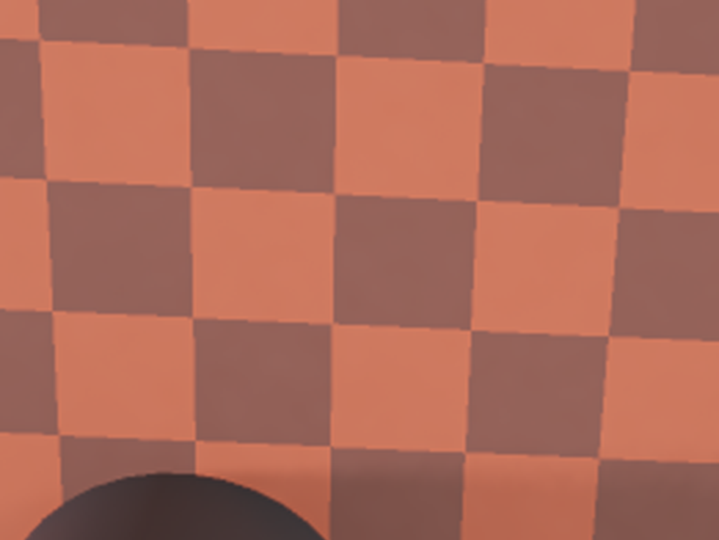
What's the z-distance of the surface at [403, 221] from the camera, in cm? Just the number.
31.6
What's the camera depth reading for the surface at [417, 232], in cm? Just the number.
31.6
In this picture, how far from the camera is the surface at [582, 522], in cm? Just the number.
33.7
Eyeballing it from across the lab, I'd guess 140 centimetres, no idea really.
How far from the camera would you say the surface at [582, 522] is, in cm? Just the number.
33.7
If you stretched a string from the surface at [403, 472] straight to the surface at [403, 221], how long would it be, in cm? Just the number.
5.4
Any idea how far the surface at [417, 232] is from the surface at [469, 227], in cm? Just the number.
1
